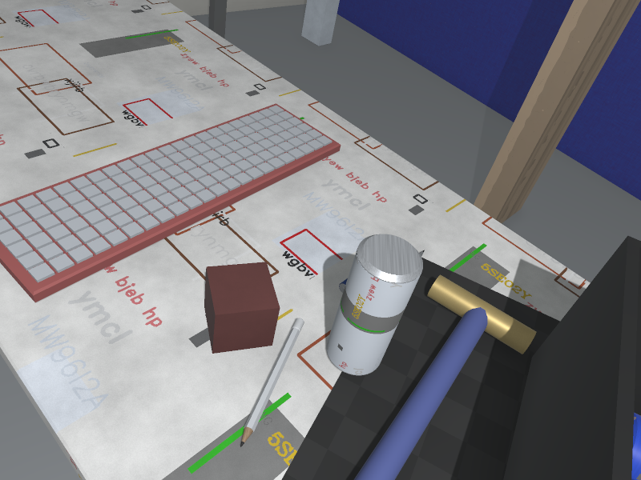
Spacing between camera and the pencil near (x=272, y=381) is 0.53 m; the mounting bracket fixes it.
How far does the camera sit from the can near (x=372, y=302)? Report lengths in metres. It's 0.48 m away.
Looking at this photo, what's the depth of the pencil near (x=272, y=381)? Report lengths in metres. It's 0.53 m away.
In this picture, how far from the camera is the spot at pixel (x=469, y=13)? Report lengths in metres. It's 3.28 m away.
